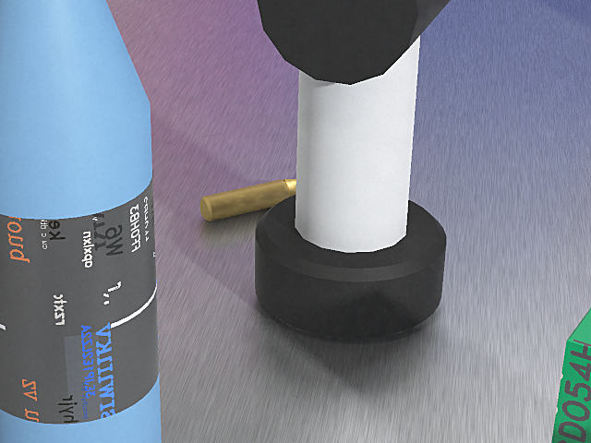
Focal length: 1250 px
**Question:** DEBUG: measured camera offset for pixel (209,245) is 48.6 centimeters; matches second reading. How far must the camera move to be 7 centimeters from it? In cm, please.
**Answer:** 41.6 centimeters.

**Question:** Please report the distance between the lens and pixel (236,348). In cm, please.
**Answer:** 42.3 centimeters.

